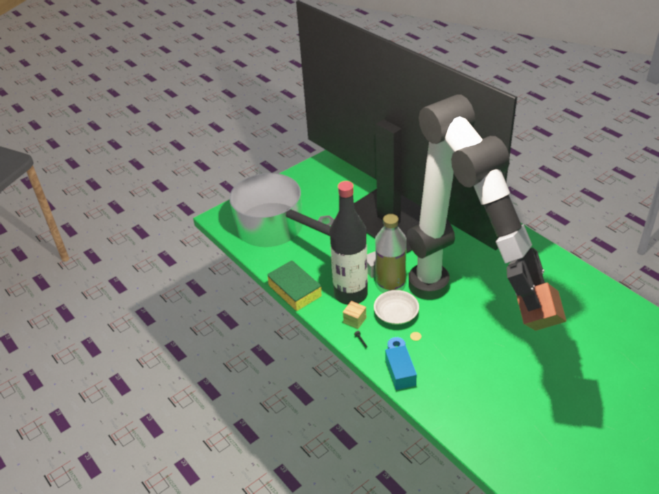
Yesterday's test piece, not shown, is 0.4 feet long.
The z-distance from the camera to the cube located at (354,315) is 5.3 feet.
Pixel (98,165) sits 10.8 feet from the camera.
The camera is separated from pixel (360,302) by 5.5 feet.
